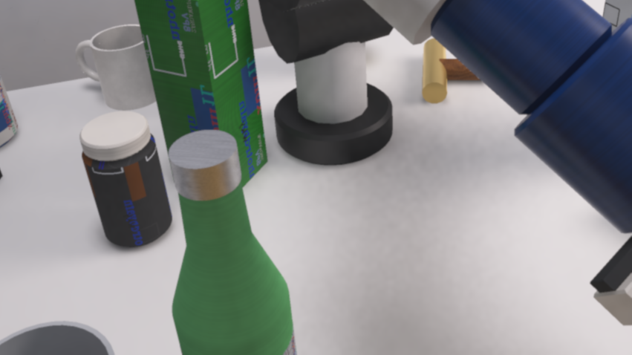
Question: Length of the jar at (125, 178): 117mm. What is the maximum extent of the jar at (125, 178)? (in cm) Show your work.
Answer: Real size = 11.7 cm (as stated)
There's nothing to calculate: the length is 11.7 cm.
